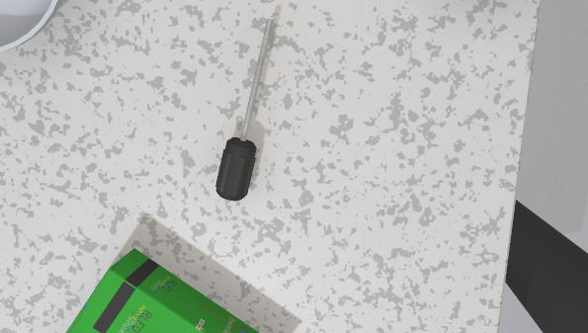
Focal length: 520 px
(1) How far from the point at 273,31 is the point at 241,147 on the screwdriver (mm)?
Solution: 84 mm.
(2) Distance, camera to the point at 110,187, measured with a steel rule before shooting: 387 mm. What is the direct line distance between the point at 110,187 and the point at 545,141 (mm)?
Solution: 1093 mm.
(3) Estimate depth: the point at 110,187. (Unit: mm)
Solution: 387 mm.
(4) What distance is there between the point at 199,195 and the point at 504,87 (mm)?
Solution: 227 mm.
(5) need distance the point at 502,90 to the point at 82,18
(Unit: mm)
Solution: 290 mm.
